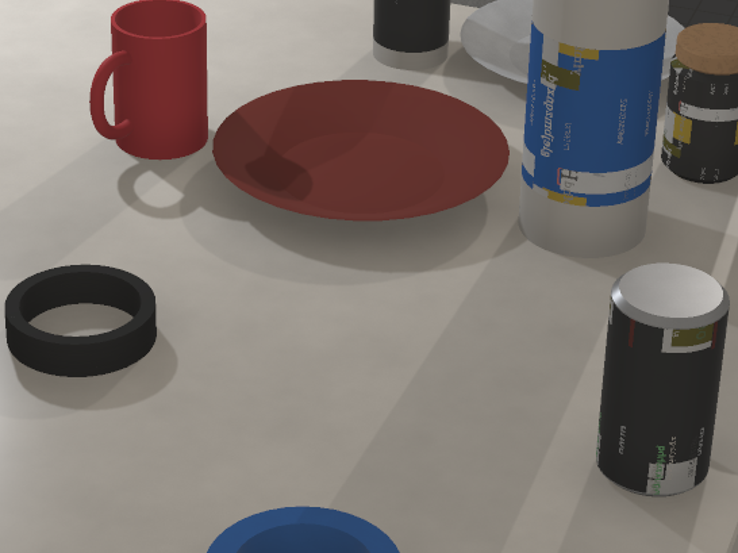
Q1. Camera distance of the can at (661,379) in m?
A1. 1.26

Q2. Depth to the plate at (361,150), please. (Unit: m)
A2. 1.65

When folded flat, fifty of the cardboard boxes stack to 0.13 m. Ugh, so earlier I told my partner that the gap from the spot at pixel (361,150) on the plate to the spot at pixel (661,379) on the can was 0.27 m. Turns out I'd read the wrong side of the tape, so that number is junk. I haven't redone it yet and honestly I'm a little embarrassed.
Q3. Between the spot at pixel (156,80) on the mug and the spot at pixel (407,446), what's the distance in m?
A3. 0.39

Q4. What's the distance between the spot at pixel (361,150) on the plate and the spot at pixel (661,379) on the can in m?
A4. 0.45

